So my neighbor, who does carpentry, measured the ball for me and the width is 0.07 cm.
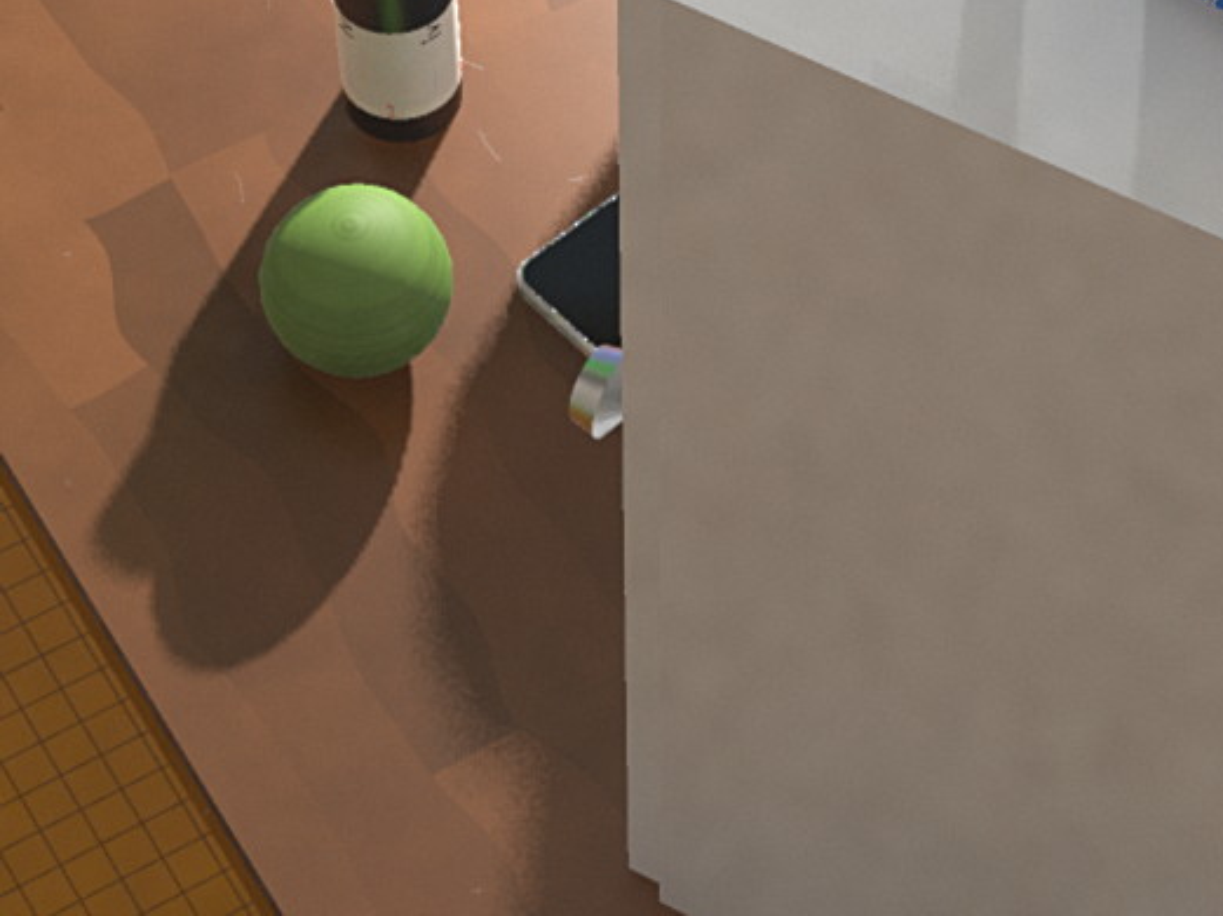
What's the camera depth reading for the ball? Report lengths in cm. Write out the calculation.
0.07 cm can't be right, so I'll go by the picture.
True size ≈ 6.7 cm
Edge pixels: (261, 281), (451, 281)
Size in the image = 451 - 261 = 190 px
Focal length ≈ 3890 px
Depth = focal length * true size / size in the image = 3890 * 6.7 / 190 = 137.2 cm
